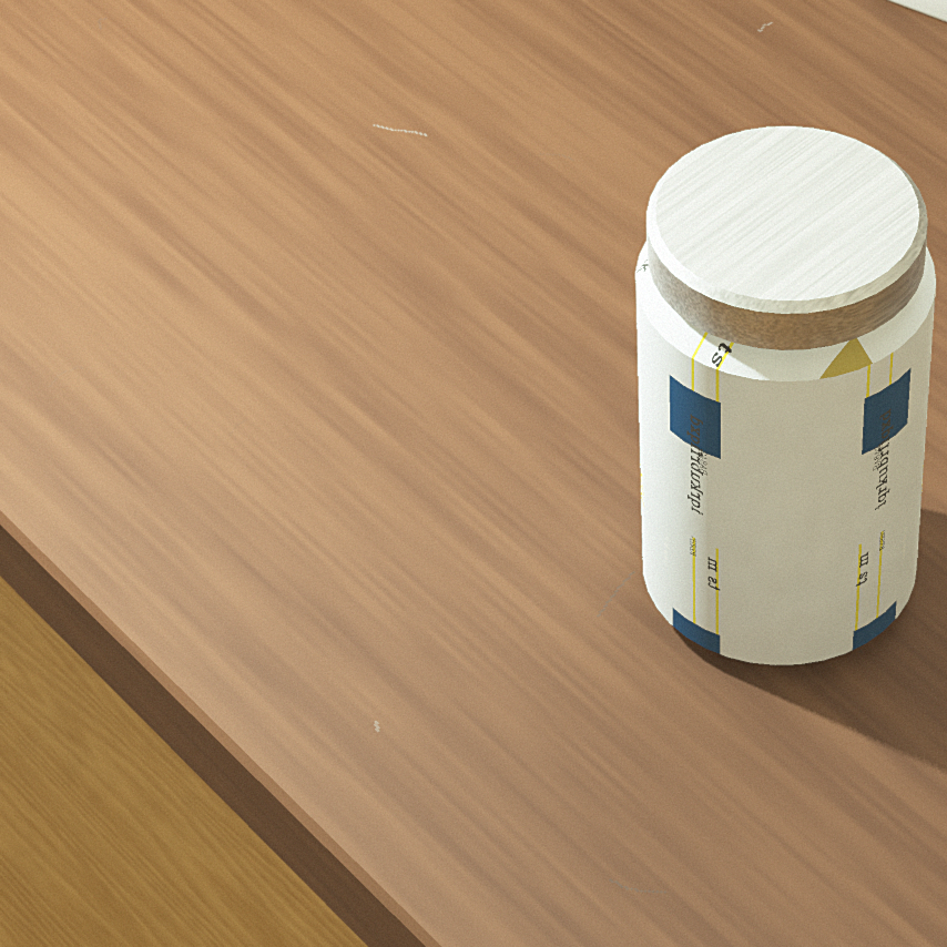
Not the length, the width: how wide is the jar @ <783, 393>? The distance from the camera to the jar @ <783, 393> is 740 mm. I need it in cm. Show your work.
Distance from the camera = 74.0 cm (given)
Edge pixels: (639, 395), (927, 395)
Size in the image = 927 − 639 = 288 px
Focal length ≈ 3180 px
Physical size = distance from the camera × size in the image / focal length = 74.0 × 288 / 3180 = 6.7 cm
